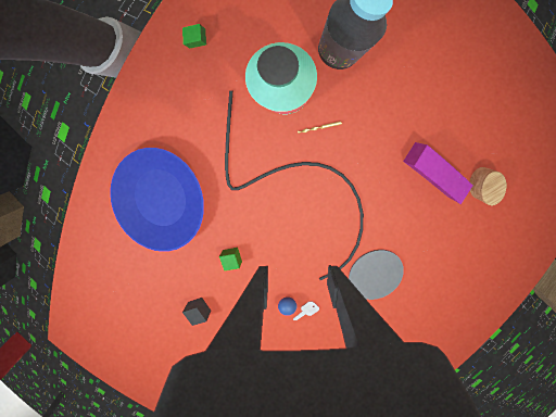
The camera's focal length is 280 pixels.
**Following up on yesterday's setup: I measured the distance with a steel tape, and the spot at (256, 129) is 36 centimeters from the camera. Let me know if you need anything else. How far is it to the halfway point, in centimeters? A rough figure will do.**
18

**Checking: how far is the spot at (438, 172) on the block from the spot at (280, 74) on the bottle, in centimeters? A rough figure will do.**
25

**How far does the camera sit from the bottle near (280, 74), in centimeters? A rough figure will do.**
19

